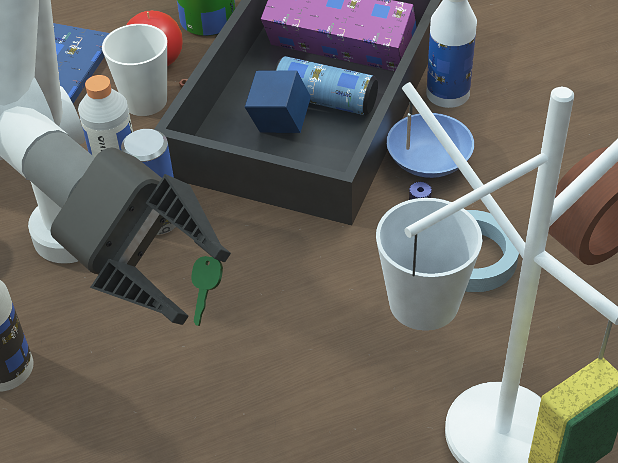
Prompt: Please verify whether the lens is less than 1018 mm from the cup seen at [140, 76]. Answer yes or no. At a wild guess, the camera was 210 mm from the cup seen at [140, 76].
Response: no

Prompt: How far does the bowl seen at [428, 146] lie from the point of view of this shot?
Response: around 1452 mm

